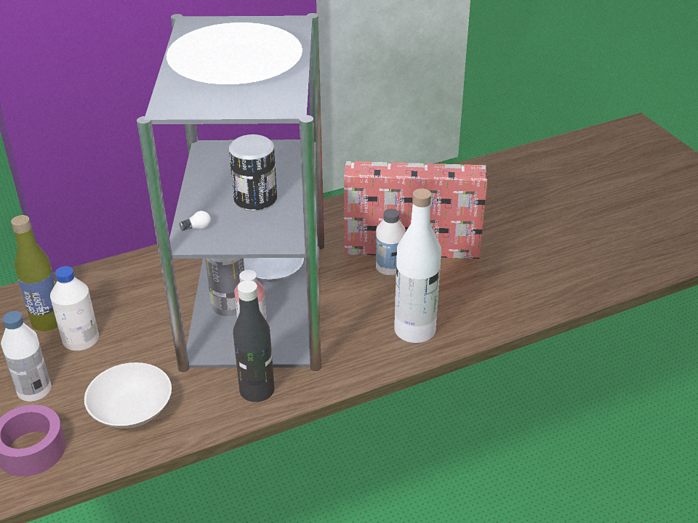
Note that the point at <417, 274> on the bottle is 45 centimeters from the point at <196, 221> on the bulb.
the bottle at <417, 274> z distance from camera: 191 centimeters
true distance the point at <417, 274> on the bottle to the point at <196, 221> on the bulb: 45 centimeters
